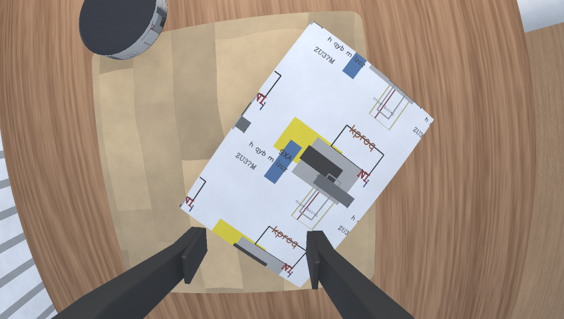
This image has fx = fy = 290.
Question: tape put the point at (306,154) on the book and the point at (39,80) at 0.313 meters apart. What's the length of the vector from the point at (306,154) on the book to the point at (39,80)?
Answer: 0.313 meters.

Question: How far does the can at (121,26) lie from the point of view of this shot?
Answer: ~0.202 meters.

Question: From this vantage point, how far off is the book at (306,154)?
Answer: ~0.236 meters.

